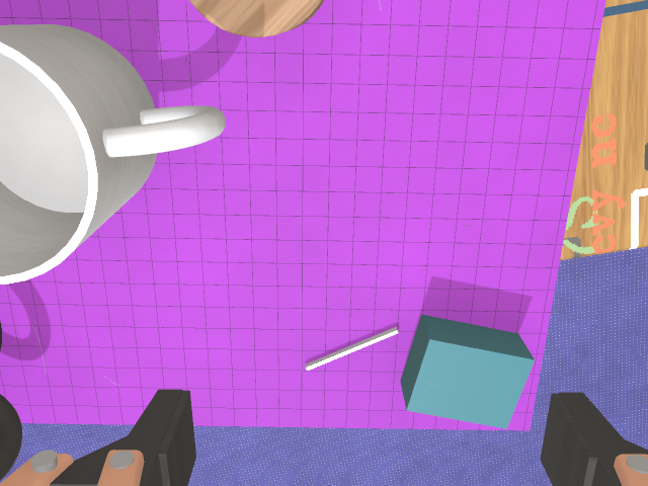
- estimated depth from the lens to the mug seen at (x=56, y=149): 0.256 metres
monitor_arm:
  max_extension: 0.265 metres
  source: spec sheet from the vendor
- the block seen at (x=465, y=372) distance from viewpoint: 0.273 metres
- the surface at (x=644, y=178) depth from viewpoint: 0.265 metres
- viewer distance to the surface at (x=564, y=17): 0.241 metres
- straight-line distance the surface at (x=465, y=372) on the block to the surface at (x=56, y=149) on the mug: 0.211 metres
